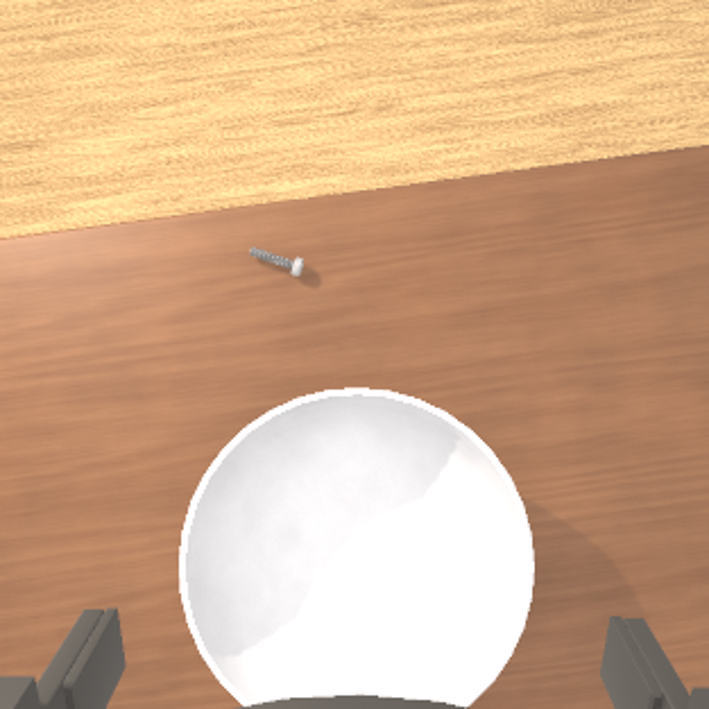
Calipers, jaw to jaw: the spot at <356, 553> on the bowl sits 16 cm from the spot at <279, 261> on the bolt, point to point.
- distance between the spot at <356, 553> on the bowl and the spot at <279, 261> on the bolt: 16 cm
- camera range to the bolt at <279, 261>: 37.5 cm
